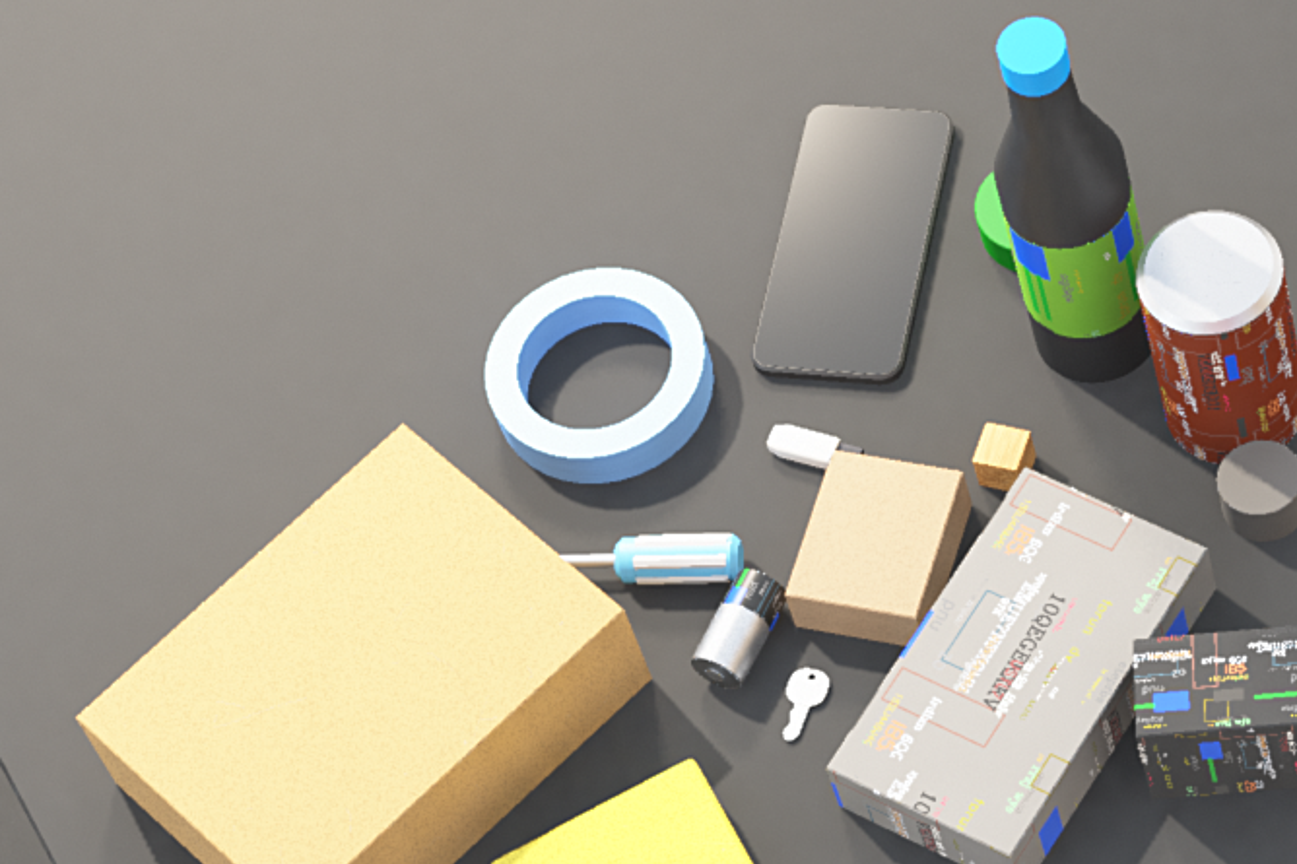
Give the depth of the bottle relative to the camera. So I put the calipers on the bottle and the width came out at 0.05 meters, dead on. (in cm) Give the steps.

Actual size ≈ 5.0 cm, as given
Opposite edges: (1002, 214), (1131, 185)
Apparent size = √((1131 − 1002)² + (214 − 185)²) = 132 px
Focal length ≈ 5220 px
Distance = focal length × actual size ÷ apparent size = 5220 × 5.0 ÷ 132 = 197.7 cm
